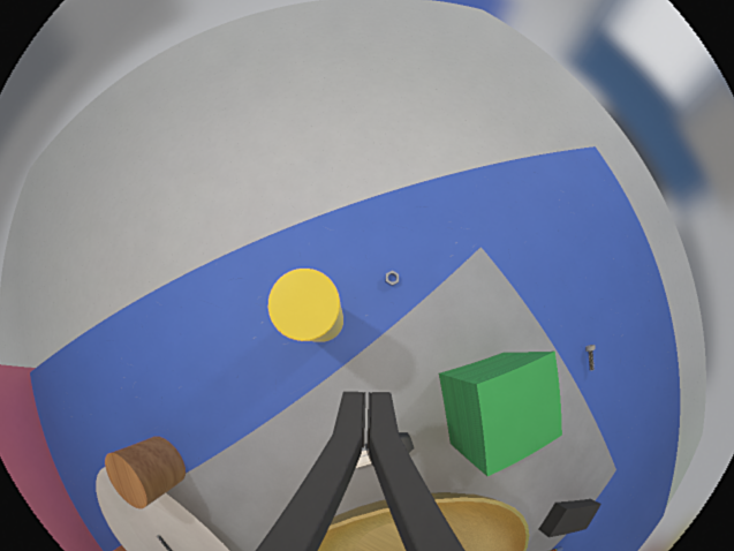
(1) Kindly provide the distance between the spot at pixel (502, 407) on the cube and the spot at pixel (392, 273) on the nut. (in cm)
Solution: 12 centimeters
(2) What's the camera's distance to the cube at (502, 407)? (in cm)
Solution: 11.3 centimeters
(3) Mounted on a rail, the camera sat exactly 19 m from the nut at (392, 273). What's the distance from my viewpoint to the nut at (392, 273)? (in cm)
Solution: Roughly 19 centimeters. The 19 m figure must have the wrong number or unit.
